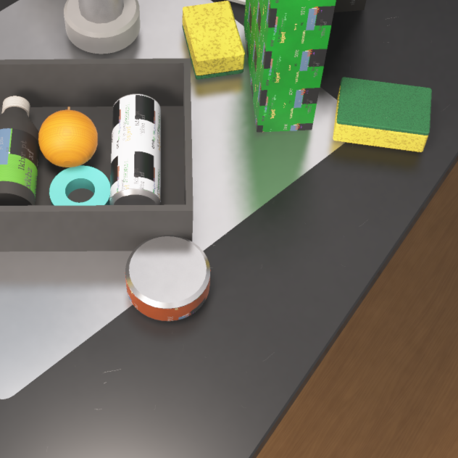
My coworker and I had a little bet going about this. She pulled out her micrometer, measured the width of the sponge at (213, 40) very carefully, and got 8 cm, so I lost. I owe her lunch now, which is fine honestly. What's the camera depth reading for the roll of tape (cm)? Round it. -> 141
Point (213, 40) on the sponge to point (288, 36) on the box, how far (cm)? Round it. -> 23
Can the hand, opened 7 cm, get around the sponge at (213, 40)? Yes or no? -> No
